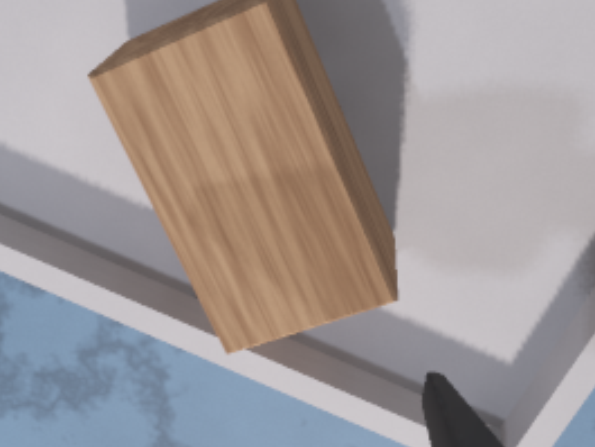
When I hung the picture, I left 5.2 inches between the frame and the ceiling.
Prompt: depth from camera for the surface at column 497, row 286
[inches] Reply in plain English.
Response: The depth is 8.7 inches.

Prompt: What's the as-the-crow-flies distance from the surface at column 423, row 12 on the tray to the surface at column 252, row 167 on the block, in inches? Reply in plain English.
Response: Around 2.1 inches.

